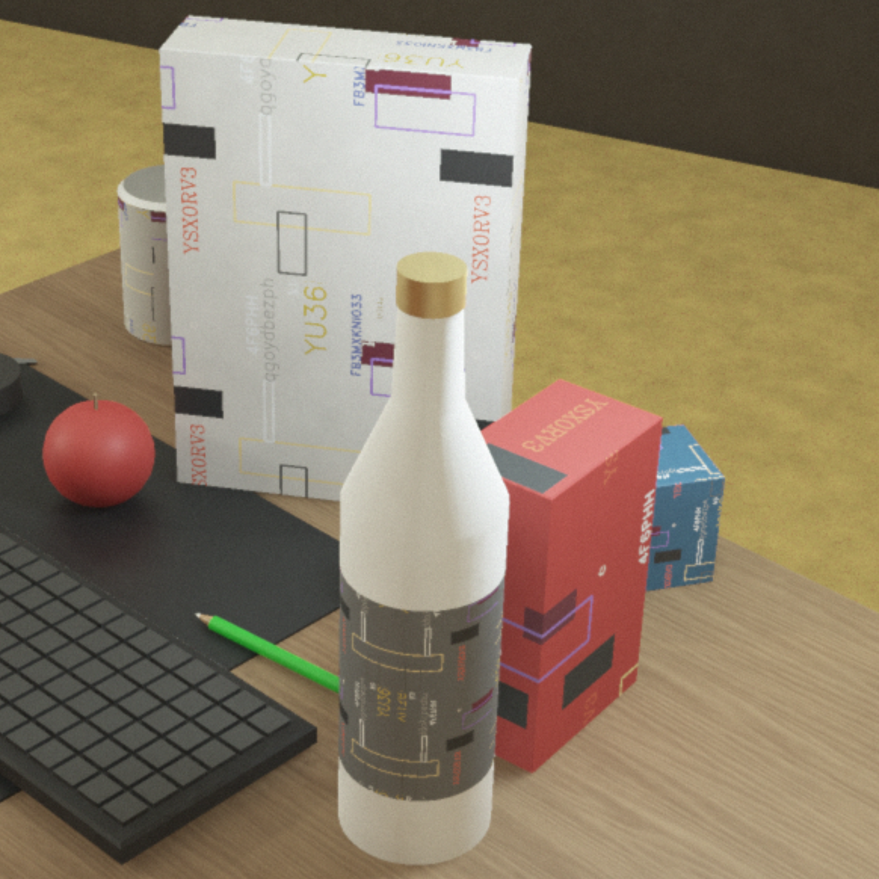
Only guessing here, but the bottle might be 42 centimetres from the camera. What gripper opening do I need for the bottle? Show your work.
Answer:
Distance ≈ 91.9 cm
Endpoints: (340, 558), (504, 559)
Apparent size = √((504 - 340)² + (559 - 558)²) = 164 px
Focal length ≈ 2040 px
Physical size = distance · apparent size / focal length = 91.9 · 164 / 2040 = 7.4 cm
